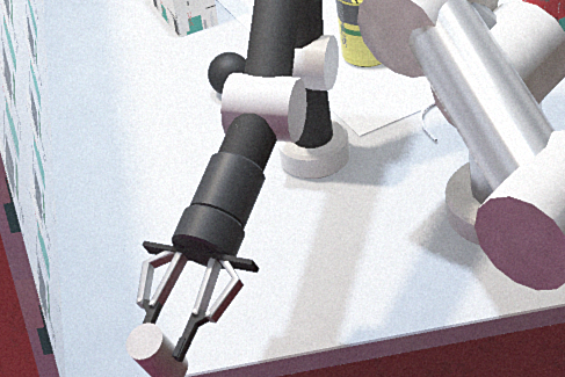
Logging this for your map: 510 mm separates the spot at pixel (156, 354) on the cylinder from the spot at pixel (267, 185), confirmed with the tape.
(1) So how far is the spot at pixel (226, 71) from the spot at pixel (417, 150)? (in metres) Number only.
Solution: 0.28
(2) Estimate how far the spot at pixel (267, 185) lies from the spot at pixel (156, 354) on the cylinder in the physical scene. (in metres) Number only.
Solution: 0.51
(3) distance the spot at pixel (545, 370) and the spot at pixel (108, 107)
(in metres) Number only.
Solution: 1.13
